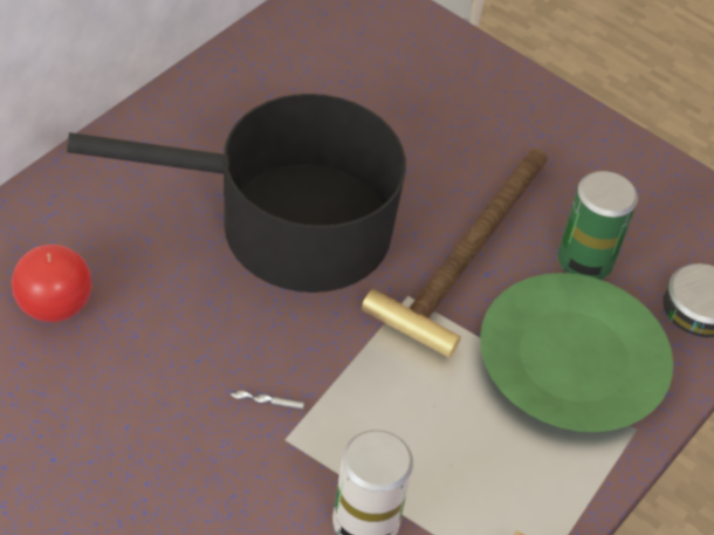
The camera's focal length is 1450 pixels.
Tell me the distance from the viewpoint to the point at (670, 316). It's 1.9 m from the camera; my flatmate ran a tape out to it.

1.9 m.

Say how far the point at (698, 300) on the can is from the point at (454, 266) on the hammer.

Roughly 0.3 m.

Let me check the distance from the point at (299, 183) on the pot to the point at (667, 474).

Roughly 1.1 m.

